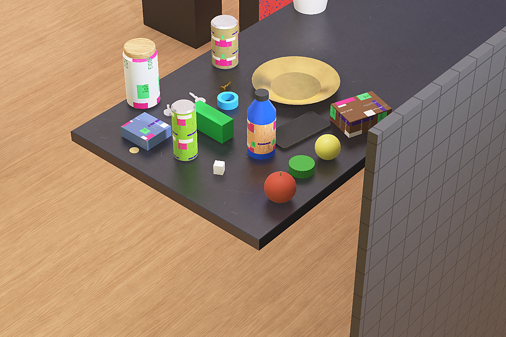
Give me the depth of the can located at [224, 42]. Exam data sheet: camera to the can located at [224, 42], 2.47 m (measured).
2.47 m.

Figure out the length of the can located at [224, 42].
0.13 m.

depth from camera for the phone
2.31 m.

